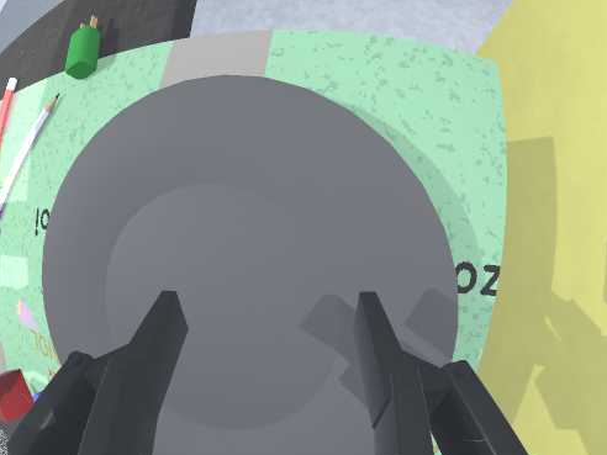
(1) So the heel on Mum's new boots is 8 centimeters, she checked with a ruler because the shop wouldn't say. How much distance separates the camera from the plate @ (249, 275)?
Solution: I'd say 13.1 centimeters.
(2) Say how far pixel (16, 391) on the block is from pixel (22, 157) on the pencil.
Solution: Looks like 22.4 centimeters.
